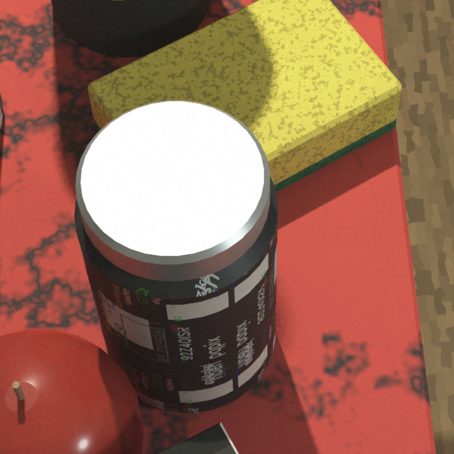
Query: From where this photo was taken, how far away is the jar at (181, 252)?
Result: About 14.9 in.
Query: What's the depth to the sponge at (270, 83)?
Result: 20.7 in.
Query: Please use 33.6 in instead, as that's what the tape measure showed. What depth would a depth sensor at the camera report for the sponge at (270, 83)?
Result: Using the given value, 33.6 in.
